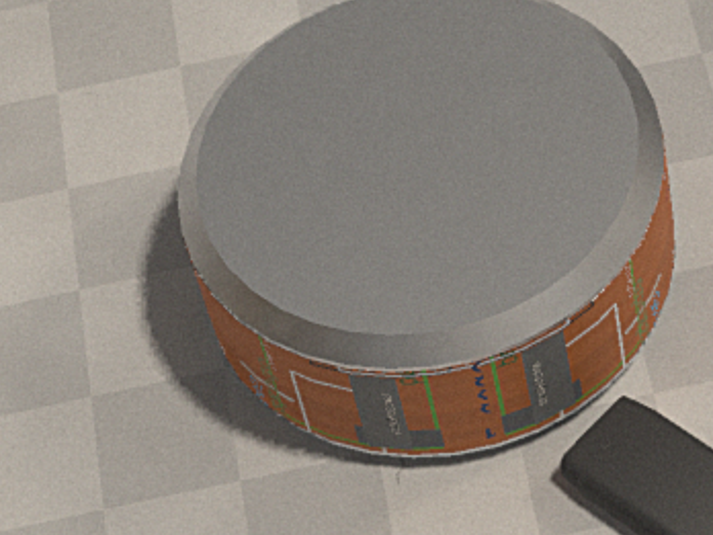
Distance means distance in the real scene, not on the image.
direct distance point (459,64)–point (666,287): 53 millimetres.
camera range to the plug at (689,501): 491 millimetres.
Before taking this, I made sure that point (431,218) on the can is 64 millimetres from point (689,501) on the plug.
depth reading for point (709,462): 492 millimetres.
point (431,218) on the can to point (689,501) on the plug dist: 64 millimetres.
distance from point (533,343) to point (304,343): 38 millimetres.
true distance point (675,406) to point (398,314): 55 millimetres.
